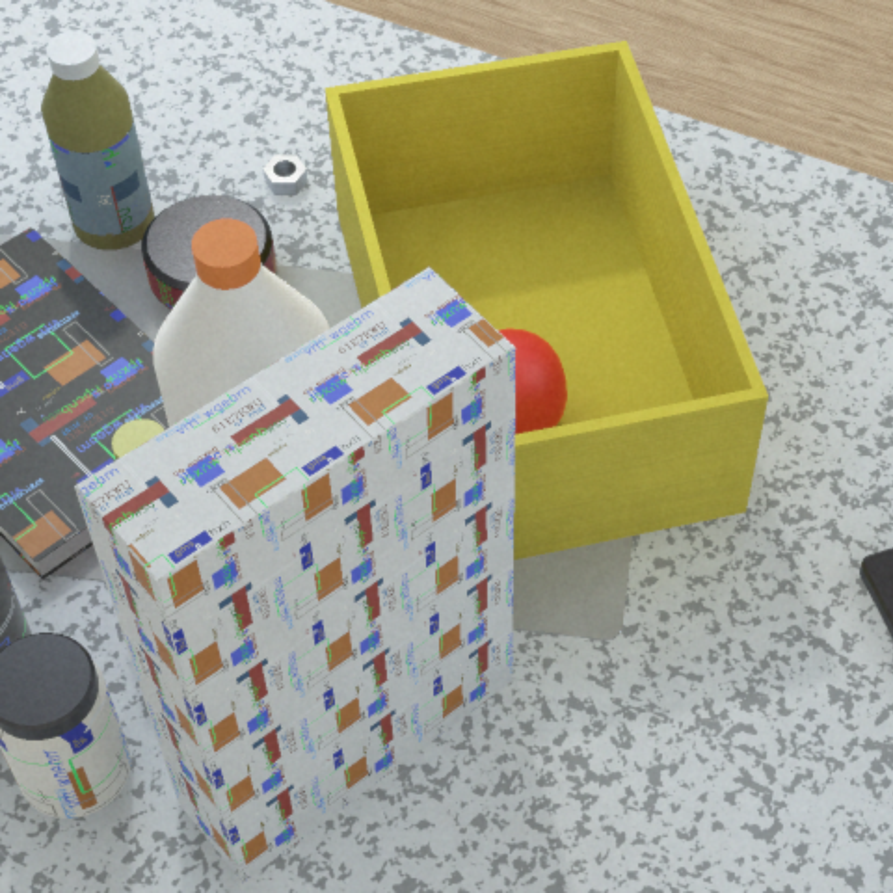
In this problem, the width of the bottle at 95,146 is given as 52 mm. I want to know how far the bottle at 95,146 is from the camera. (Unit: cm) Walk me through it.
Actual size ≈ 5.2 cm (your figure)
Edges: (53, 150), (134, 130)
Size in pixels = √((134 − 53)² + (150 − 130)²) = 83 px
Focal length ≈ 1880 px
Depth = focal length × actual size ÷ size in pixels = 1880 × 5.2 ÷ 83 = 117.8 cm
